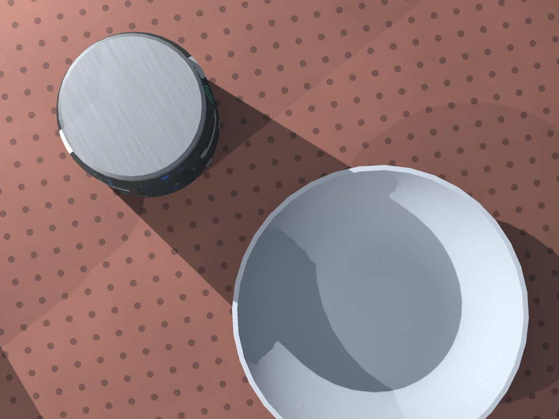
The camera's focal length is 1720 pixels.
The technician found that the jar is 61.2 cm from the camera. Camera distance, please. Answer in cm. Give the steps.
Depth = 61.2 cm, as given
So the depth is 61.2 cm.
